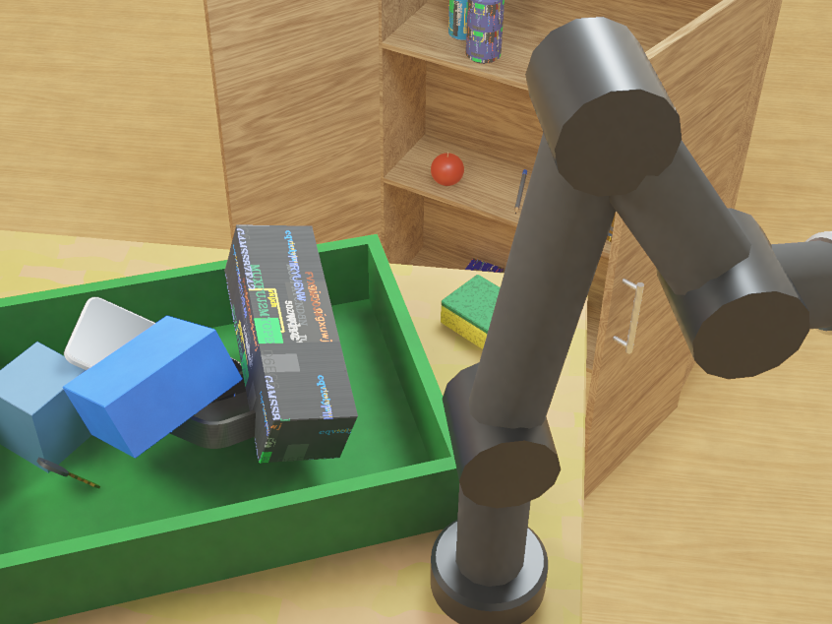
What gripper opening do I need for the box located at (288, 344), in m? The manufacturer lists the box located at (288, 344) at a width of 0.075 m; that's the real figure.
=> 0.075 m.
